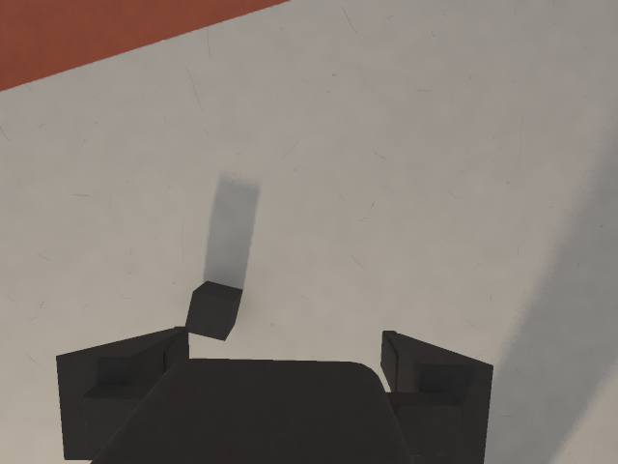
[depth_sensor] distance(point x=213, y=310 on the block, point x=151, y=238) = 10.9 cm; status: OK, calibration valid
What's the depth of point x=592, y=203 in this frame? About 31.9 cm.
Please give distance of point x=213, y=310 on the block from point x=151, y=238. 10.9 cm.
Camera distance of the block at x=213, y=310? About 28.3 cm.
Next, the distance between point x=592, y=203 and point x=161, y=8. About 165.5 cm.
